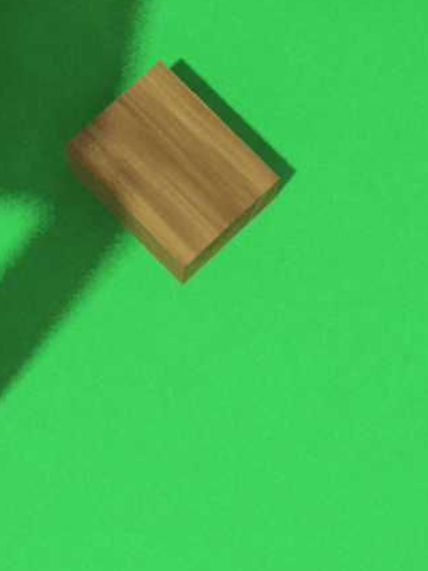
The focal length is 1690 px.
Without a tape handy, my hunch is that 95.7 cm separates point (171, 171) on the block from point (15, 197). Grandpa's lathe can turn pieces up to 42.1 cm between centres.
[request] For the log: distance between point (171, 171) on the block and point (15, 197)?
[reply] ~4.8 cm.
